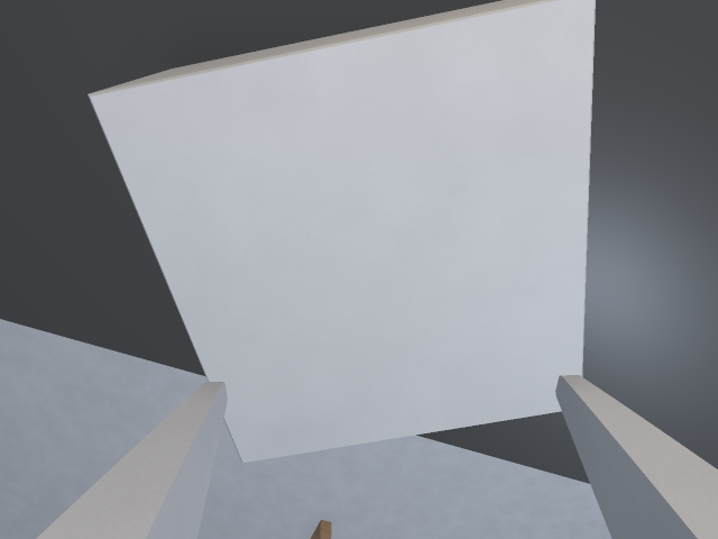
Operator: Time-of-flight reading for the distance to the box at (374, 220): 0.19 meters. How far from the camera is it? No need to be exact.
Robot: 0.19 meters
